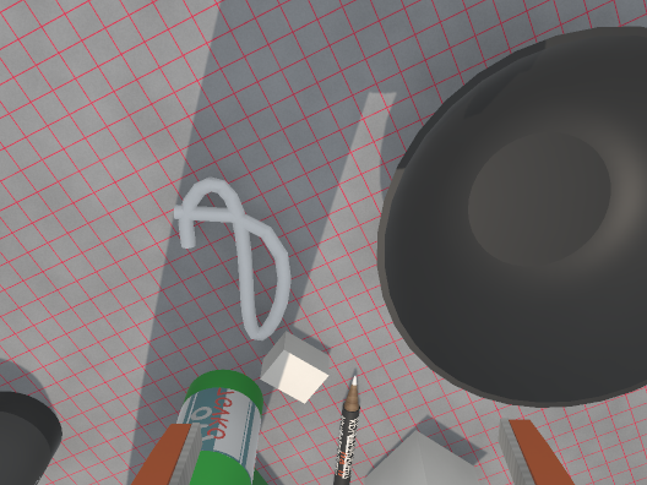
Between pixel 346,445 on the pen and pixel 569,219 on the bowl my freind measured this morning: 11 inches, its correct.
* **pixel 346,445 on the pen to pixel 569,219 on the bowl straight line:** 11 inches.
